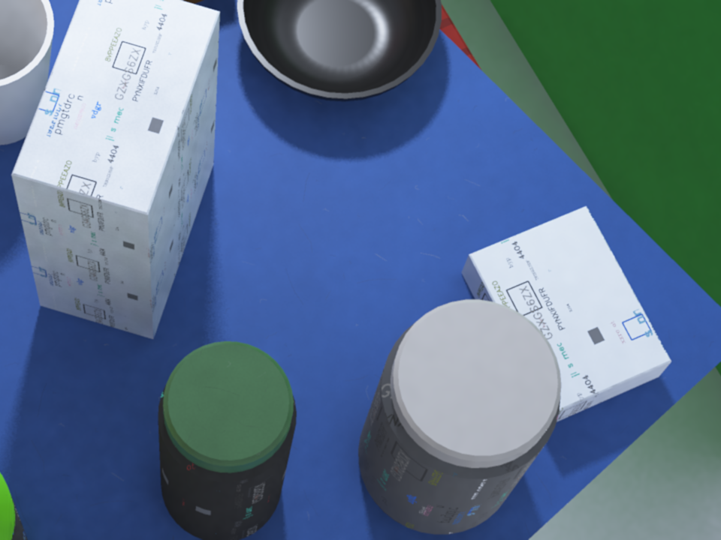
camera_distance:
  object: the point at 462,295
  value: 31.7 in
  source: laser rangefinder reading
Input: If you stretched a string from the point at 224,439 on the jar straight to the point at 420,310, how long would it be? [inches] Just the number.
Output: 7.2
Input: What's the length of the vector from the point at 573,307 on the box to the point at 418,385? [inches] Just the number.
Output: 5.6
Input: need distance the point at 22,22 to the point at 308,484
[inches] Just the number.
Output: 9.4
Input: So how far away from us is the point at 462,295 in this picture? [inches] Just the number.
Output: 31.7
